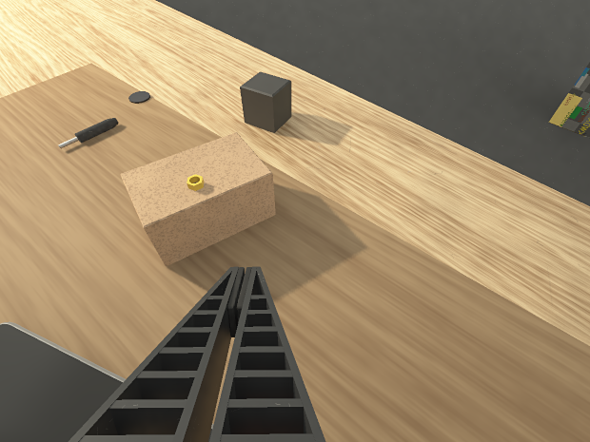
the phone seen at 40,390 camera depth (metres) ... 0.17
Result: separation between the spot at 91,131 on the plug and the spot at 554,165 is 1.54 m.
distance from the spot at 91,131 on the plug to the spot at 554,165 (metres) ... 1.54
